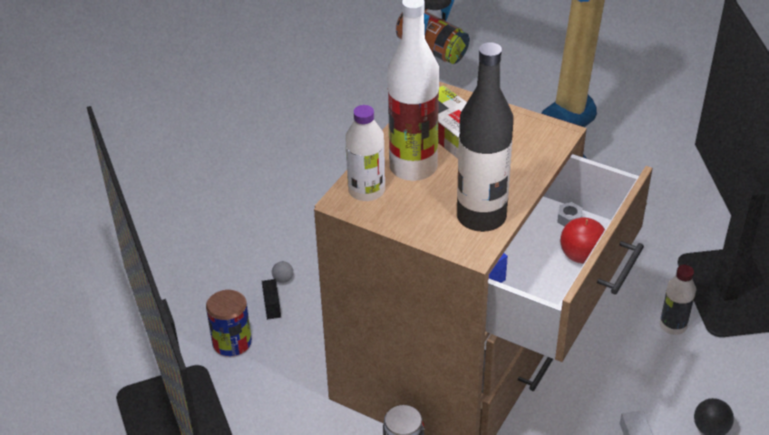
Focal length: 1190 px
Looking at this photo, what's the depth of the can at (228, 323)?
2.12 metres
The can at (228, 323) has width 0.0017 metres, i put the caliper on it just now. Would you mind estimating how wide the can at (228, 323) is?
It looks closer to 0.07 metres, so I'd double-check that 0.0017 metres.
